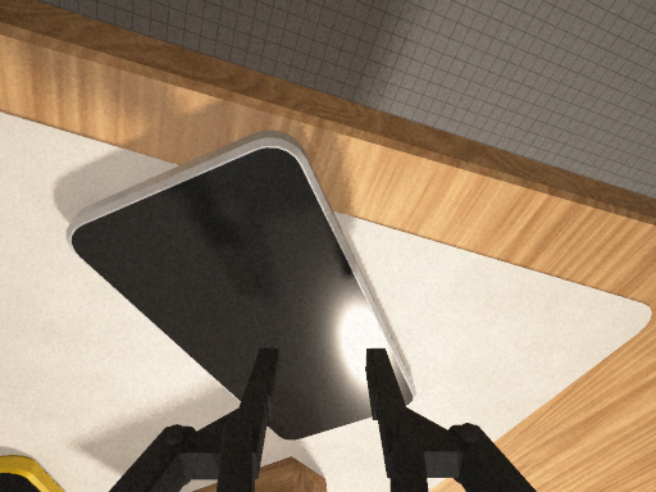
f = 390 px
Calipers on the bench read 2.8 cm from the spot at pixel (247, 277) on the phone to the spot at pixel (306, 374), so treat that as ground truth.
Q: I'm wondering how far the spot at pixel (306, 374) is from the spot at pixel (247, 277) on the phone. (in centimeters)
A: 2.8
